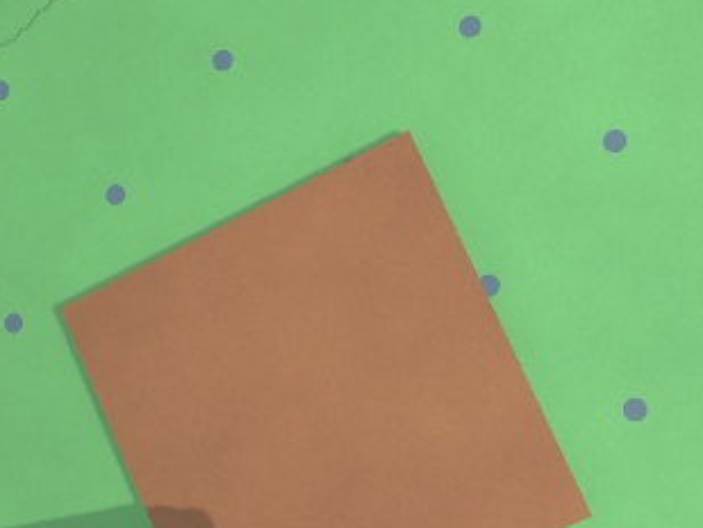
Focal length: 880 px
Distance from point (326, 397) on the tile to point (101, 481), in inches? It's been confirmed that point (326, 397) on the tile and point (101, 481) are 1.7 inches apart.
1.7
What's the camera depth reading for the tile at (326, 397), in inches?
5.5
